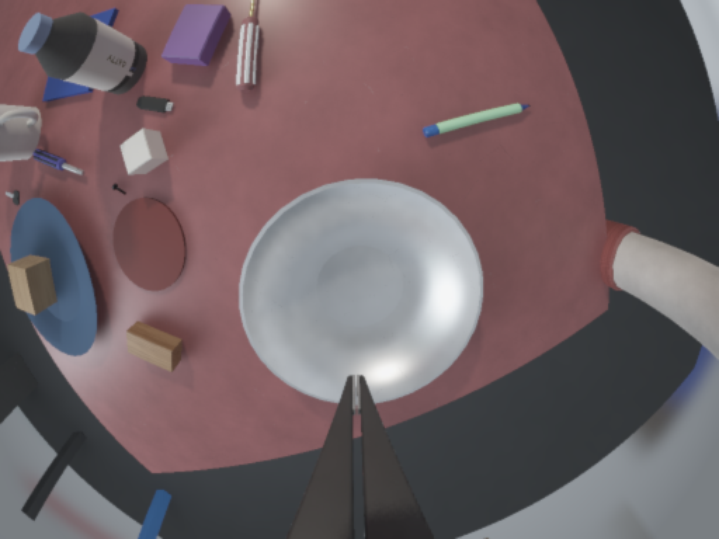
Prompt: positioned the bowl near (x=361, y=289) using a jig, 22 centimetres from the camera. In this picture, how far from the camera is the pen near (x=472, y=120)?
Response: 18.2 centimetres.

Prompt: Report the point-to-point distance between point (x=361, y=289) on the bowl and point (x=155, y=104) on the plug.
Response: 22.2 centimetres.

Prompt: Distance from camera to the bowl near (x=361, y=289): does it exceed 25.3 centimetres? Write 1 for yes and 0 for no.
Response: 0

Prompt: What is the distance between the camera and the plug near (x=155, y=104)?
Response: 15.9 centimetres.

